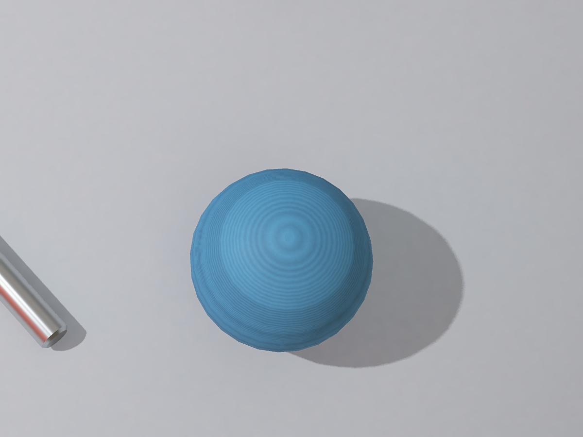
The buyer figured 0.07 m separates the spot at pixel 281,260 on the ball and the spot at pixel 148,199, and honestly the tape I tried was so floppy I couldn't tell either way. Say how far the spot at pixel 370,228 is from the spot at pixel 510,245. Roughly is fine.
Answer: 0.05 m
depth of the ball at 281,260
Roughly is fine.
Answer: 0.27 m
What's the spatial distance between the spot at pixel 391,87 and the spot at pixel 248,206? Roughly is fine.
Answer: 0.1 m
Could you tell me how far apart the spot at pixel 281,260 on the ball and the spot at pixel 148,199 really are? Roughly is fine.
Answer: 0.08 m
